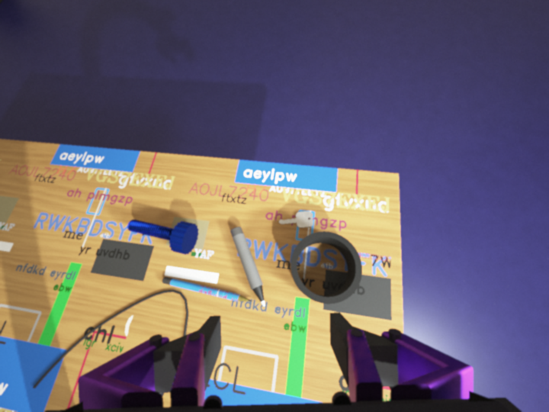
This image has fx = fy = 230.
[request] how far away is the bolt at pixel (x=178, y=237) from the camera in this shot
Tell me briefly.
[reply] Roughly 33 centimetres.
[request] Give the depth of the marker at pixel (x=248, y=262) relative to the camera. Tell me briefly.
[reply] 33.9 centimetres from the camera.
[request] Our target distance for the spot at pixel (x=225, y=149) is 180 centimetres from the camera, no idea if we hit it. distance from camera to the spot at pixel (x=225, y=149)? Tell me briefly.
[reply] 124.9 centimetres from the camera.
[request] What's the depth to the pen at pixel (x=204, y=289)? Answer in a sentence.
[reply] I'd estimate 34 centimetres.
